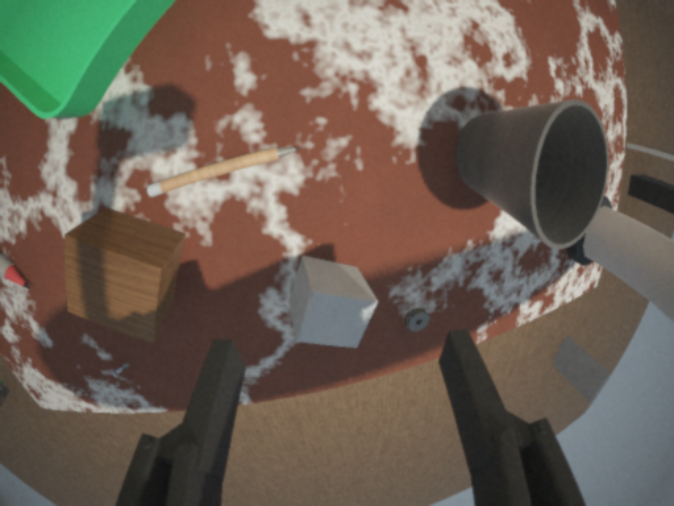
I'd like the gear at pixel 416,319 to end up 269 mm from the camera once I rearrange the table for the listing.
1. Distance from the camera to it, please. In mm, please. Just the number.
238
